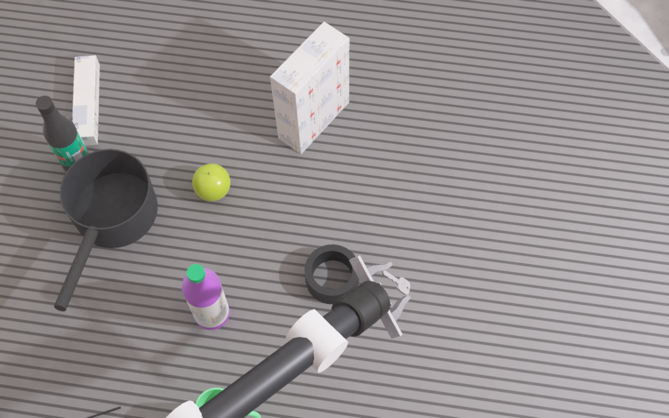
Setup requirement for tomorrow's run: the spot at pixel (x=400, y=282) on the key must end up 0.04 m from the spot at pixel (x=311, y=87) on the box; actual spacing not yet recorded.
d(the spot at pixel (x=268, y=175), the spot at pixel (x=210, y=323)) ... 0.34 m
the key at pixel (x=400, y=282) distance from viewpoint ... 1.46 m
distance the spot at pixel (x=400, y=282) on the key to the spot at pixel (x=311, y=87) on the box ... 0.47 m
